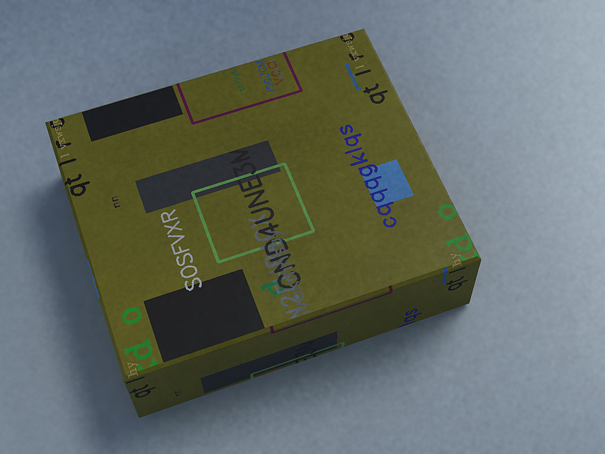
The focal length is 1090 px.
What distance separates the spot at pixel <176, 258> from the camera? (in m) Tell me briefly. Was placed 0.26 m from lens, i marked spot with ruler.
It's 0.26 m.

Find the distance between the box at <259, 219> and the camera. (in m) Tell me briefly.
That's 0.27 m.

